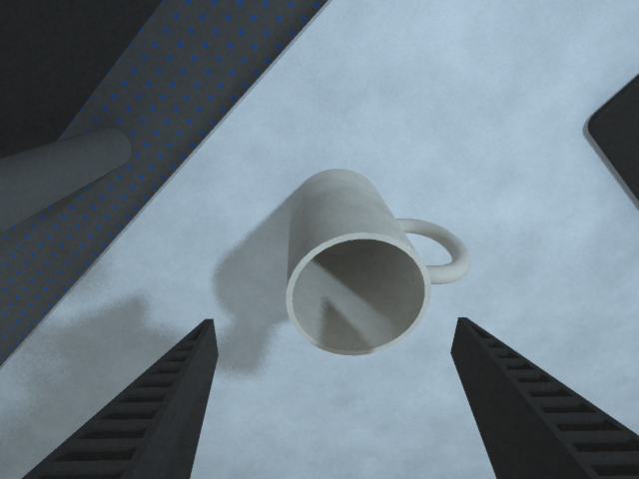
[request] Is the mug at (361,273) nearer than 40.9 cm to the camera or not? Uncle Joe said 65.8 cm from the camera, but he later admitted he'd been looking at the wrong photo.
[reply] yes
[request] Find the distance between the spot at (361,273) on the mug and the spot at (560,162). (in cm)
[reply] 16.7
